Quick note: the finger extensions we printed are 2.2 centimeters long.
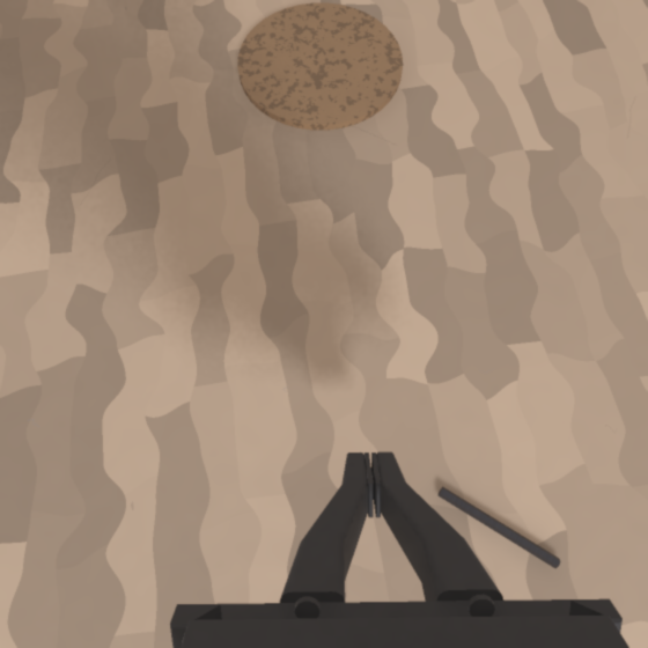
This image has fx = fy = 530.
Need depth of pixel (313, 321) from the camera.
23 centimeters
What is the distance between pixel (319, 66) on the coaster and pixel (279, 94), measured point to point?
2.9 centimeters
